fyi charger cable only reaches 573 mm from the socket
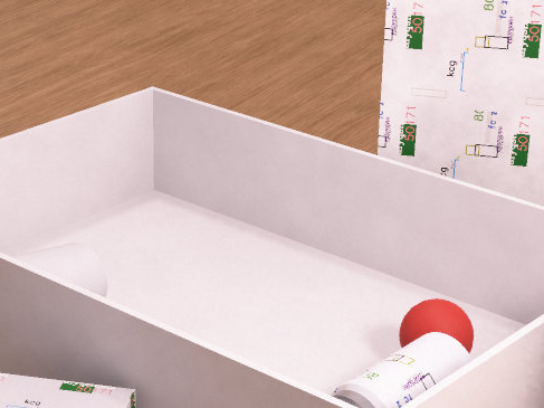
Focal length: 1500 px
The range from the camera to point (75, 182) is 1571 mm.
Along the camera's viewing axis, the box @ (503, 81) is 1422 mm out.
